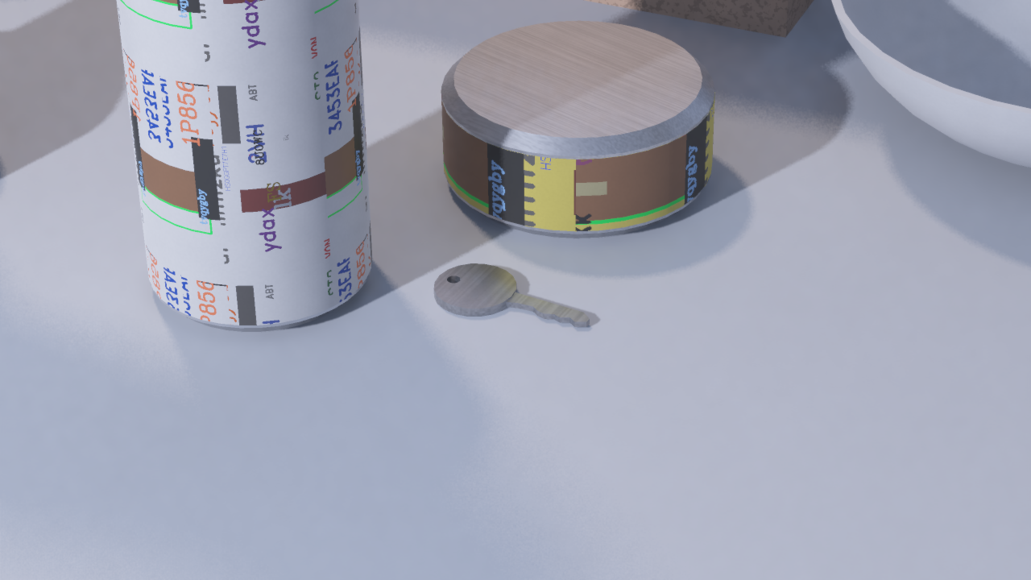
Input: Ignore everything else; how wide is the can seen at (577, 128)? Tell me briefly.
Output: Roughly 8.3 cm.
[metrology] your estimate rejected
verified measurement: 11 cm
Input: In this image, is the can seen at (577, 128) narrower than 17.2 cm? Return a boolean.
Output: true
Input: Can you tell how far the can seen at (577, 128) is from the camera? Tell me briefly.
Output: 92.6 cm from the camera.
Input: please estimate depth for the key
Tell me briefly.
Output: The depth is 90.4 cm.
